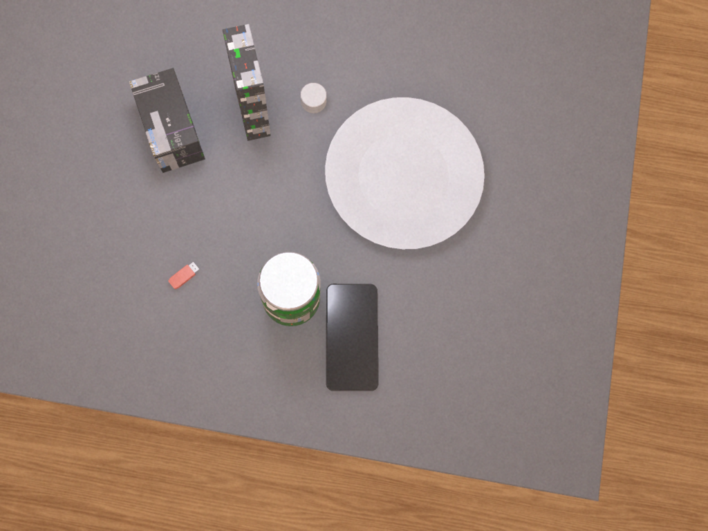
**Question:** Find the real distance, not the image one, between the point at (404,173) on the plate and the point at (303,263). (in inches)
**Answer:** approx. 10.5 inches

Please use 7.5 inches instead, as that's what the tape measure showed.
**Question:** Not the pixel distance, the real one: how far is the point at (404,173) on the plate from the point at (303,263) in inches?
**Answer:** 7.5 inches

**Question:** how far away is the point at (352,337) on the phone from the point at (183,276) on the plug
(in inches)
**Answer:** approx. 7.5 inches

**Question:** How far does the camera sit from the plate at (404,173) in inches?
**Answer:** approx. 36 inches

